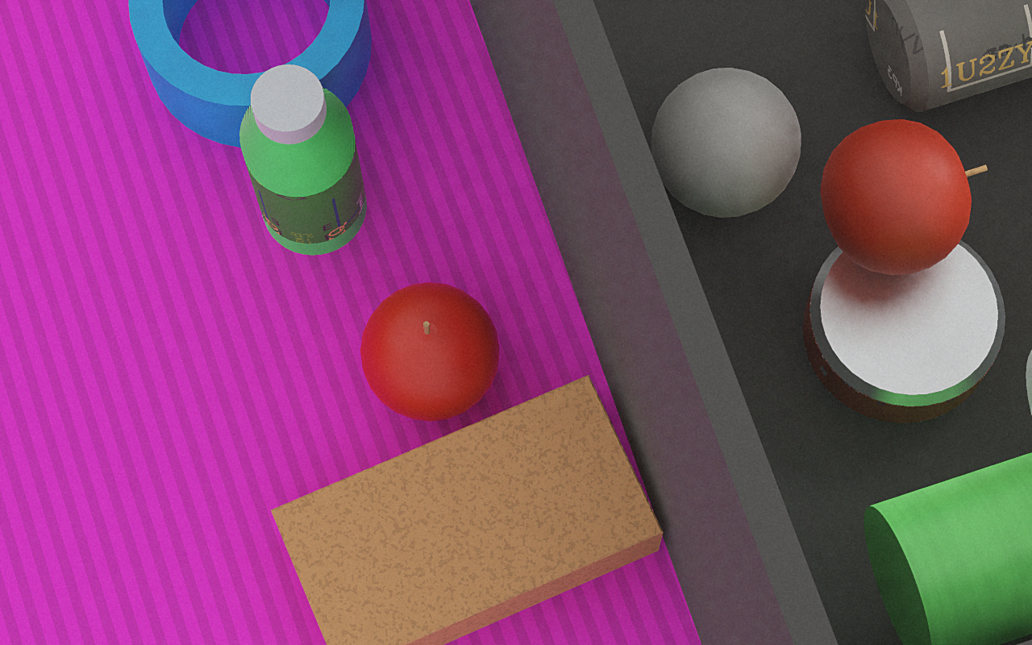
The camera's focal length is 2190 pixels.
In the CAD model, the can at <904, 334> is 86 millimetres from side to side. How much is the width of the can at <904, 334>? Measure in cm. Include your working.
Physical size ≈ 8.6 cm (from the question)
Answer: 8.6 cm
